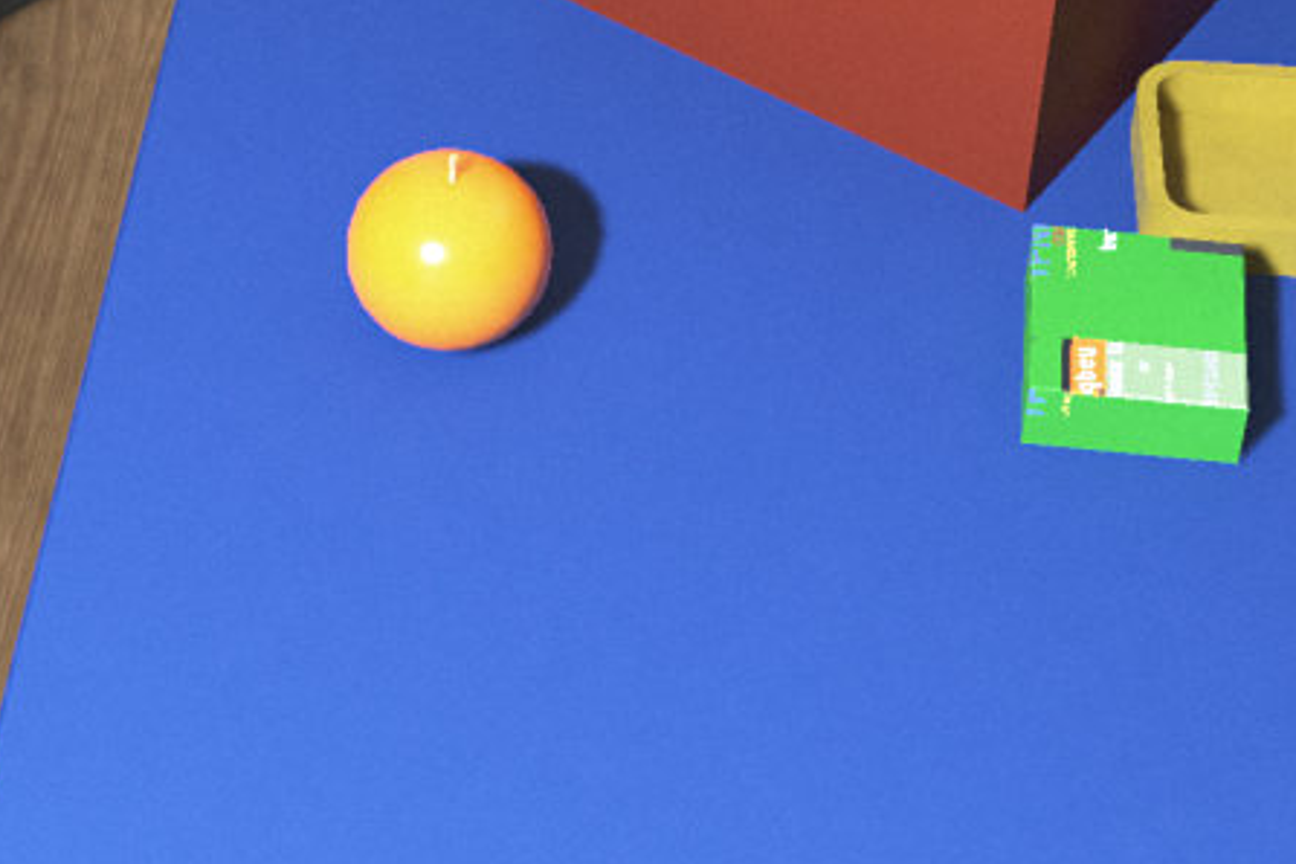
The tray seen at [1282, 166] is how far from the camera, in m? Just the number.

1.71

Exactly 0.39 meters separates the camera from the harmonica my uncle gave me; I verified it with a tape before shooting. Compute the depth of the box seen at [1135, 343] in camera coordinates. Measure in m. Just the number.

1.6

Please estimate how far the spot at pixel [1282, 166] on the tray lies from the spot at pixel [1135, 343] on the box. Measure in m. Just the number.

0.14

